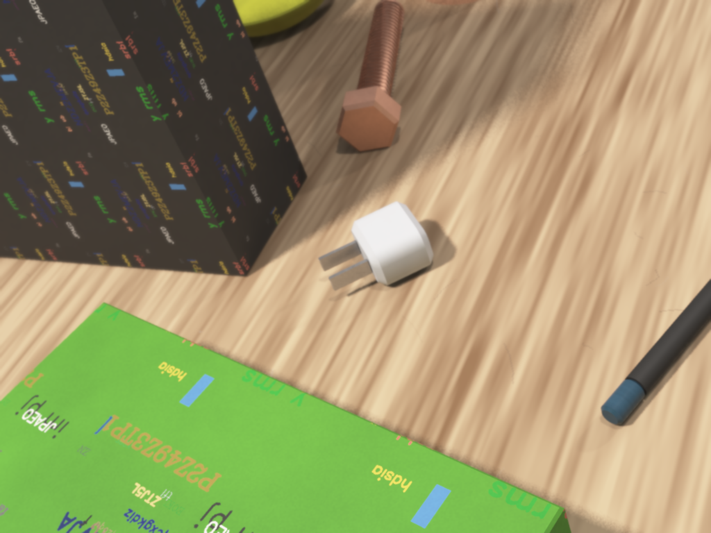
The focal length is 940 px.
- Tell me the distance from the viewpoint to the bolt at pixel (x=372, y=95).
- 40 centimeters
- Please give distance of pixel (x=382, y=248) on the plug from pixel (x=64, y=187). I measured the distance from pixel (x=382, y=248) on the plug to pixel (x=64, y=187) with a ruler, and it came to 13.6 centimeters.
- 13.6 centimeters
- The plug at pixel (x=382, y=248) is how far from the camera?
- 33.7 centimeters
